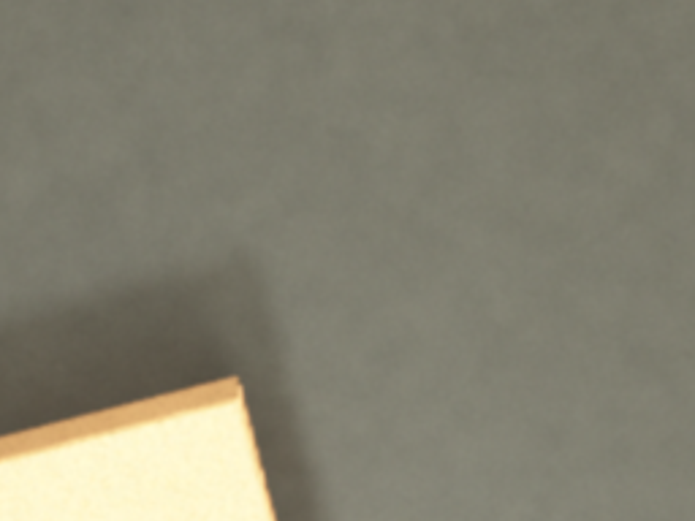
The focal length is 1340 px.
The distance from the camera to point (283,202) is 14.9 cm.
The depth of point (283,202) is 14.9 cm.
